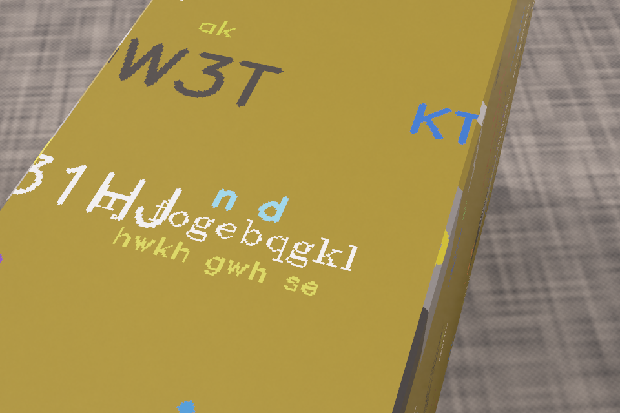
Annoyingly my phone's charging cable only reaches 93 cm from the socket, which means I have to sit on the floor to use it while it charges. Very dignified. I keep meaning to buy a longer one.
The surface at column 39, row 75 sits 43.4 cm from the camera.
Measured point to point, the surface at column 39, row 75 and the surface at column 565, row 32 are 26.1 cm apart.
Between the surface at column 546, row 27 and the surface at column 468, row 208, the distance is 32.4 cm.
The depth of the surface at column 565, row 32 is 45.5 cm.
